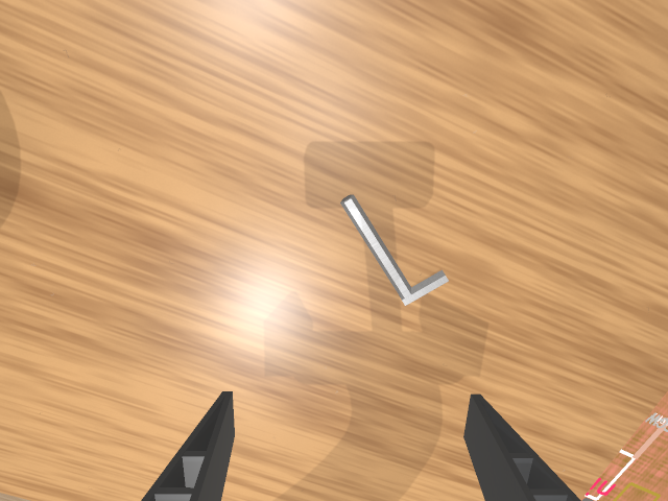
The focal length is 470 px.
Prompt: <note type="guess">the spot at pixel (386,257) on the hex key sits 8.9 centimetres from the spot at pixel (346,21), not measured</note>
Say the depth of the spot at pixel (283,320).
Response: Around 25.6 centimetres.

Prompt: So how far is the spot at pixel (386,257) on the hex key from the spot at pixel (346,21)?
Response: Around 11.2 centimetres.

